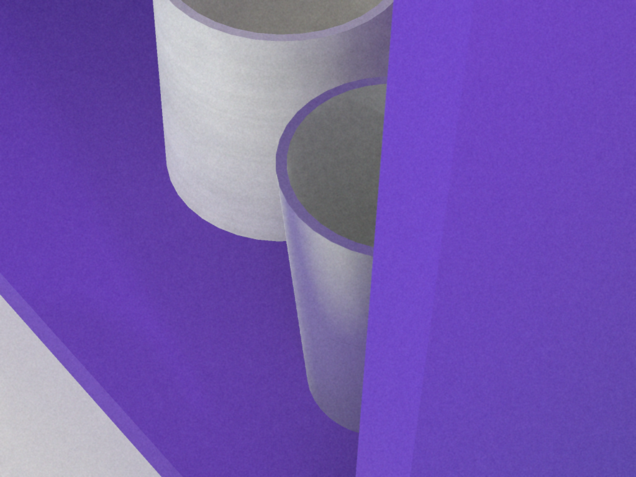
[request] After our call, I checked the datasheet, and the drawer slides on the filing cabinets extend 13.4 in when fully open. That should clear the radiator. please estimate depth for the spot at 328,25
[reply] About 20.8 in.
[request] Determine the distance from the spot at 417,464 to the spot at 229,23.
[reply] My estimate is 10.1 in.
